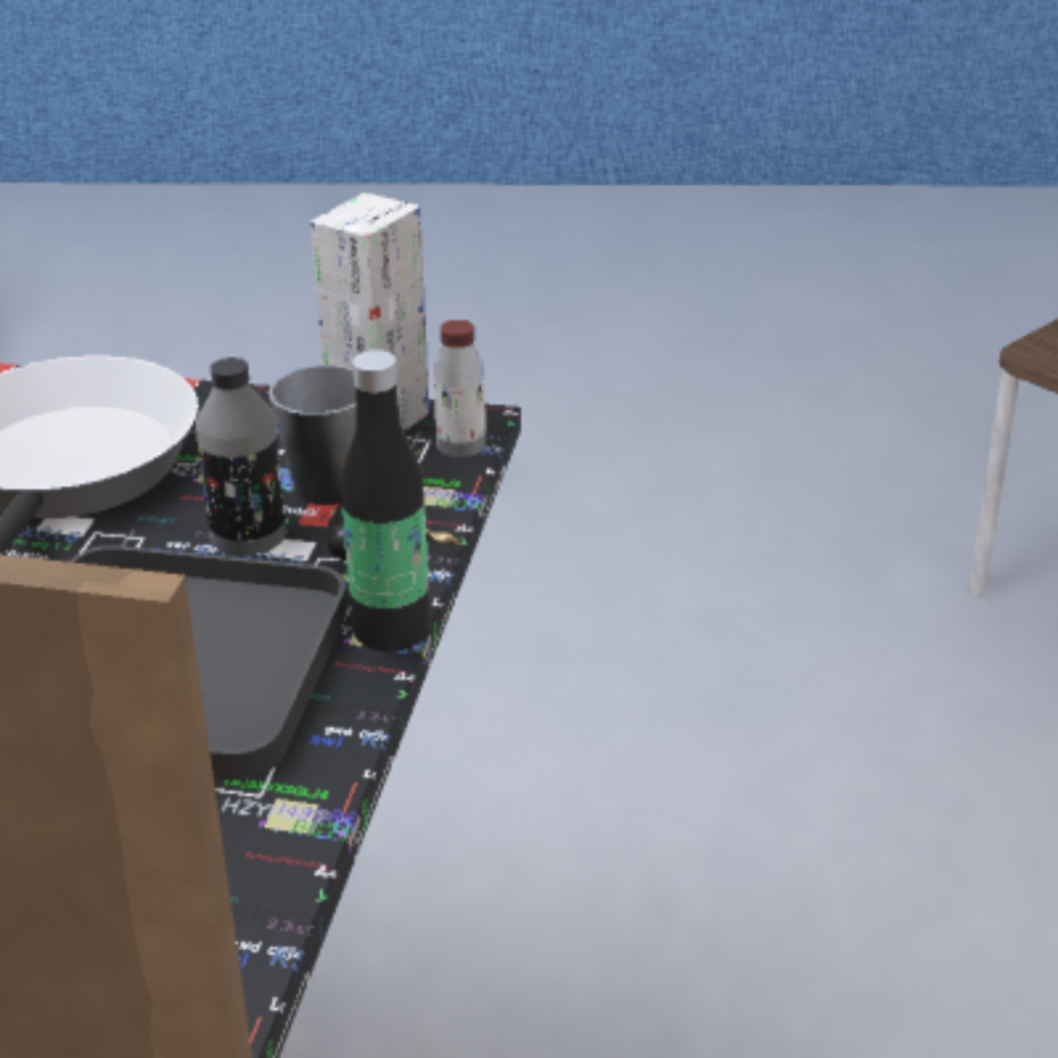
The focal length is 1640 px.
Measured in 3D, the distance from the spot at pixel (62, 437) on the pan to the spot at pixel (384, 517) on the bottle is 471 mm.
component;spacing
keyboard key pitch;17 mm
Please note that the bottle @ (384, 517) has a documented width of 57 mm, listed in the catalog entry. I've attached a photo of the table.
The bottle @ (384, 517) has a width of 57 mm.
